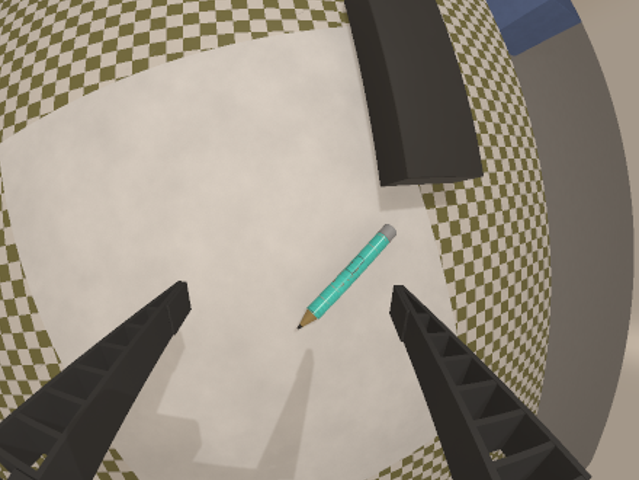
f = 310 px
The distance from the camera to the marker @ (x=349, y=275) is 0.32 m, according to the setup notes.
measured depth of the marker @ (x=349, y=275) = 0.32 m
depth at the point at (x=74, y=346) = 0.243 m
